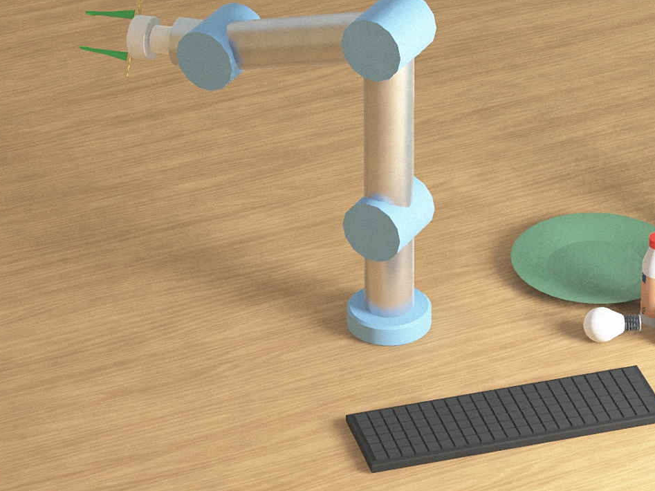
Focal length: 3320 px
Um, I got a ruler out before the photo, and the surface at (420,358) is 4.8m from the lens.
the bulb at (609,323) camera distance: 4.8m
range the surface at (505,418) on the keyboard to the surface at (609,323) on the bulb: 0.26m
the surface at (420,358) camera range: 4.8m
